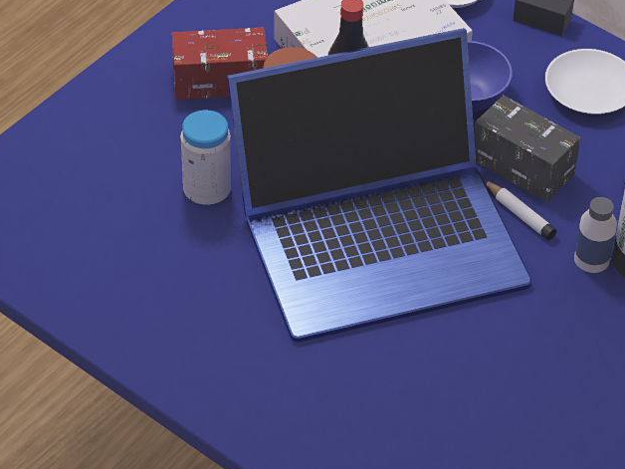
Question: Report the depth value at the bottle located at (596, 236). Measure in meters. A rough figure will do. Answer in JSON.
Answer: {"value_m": 2.6}

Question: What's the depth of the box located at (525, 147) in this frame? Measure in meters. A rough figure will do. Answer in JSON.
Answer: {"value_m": 2.7}

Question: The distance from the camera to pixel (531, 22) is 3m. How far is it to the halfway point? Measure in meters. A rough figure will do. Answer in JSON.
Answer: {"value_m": 1.5}

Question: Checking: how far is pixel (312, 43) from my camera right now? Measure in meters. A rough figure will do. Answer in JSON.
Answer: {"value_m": 2.9}

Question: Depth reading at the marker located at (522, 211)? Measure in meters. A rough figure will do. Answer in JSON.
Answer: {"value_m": 2.7}

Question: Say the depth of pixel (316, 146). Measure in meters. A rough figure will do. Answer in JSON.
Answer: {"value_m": 2.7}

